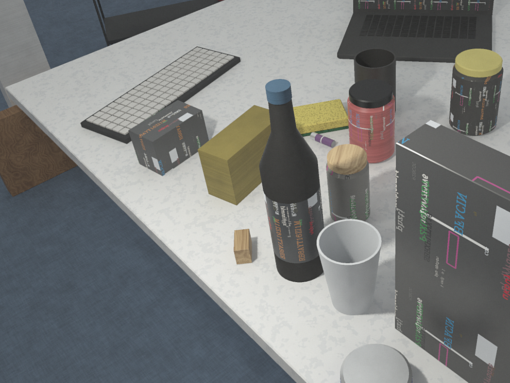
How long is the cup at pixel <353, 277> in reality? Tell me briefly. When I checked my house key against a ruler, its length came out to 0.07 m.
Maybe 0.127 m.
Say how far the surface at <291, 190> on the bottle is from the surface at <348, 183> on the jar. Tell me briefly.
It's about 0.151 m.
